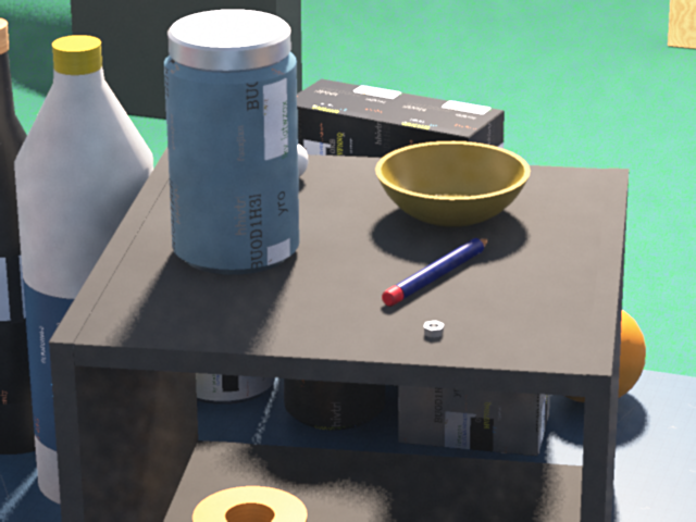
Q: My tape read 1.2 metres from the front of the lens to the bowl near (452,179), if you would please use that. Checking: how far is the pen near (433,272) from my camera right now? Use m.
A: 1.1 metres
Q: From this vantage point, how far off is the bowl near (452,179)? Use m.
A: 1.2 metres
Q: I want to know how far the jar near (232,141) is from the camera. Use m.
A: 1.07 metres
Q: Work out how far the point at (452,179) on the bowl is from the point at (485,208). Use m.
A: 0.06 metres
